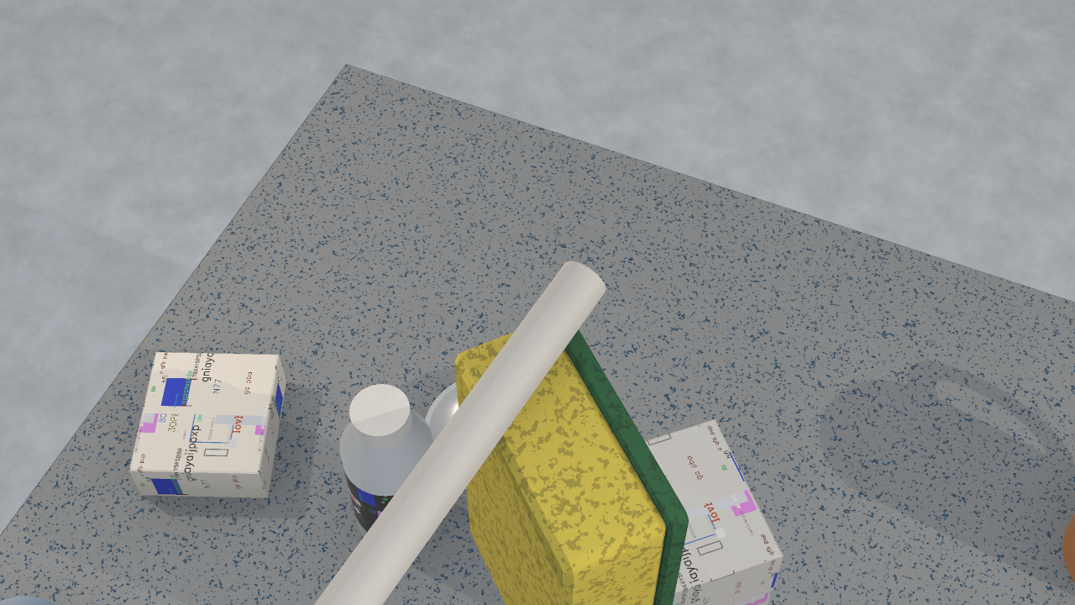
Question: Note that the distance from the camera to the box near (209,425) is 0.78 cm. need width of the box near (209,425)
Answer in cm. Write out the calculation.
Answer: 0.78 cm can't be right, so I'll go by the picture.
Depth: about 78.2 cm
Edge pixels: (139, 423), (278, 426)
Apparent span = sqrt((278 - 139)^2 + (426 - 423)^2) = 139 px
Focal length: about 1380 px
True span = depth * apparent span / focal length = 78.2 * 139 / 1380 = 7.9 cm
